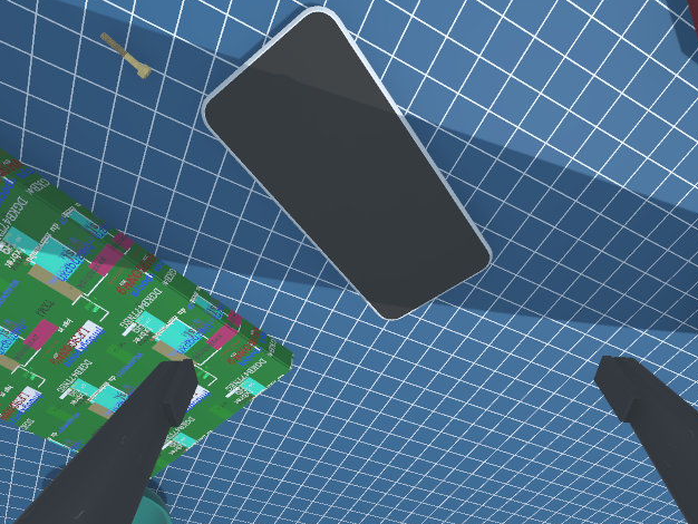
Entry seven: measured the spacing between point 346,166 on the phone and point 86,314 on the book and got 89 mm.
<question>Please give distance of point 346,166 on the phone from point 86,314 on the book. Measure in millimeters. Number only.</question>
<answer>89</answer>
